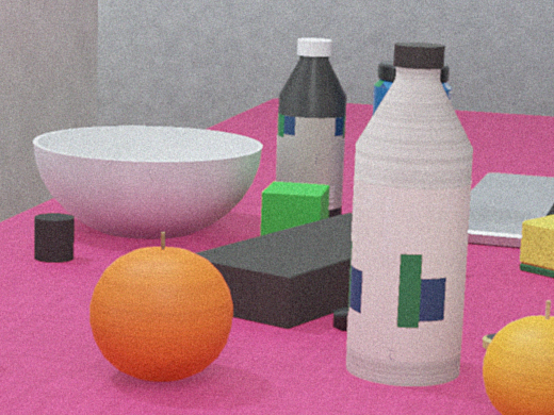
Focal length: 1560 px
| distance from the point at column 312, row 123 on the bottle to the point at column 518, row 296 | 28.6 cm |
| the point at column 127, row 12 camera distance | 455.1 cm |
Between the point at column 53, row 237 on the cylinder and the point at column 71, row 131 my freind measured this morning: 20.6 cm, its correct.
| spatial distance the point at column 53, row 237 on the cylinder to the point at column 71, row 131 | 20.6 cm |
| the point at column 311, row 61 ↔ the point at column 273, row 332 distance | 39.4 cm |
